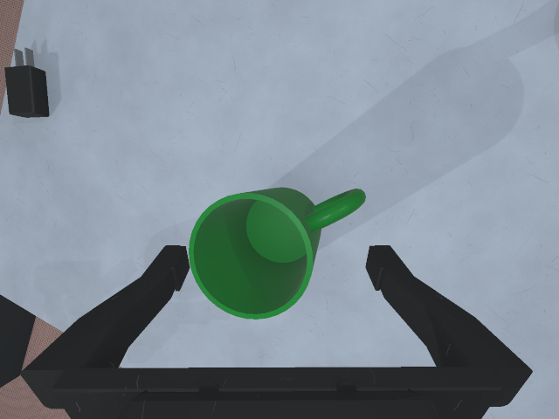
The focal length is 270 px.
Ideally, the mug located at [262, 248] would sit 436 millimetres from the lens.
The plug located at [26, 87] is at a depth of 253 millimetres.
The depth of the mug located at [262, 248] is 237 millimetres.
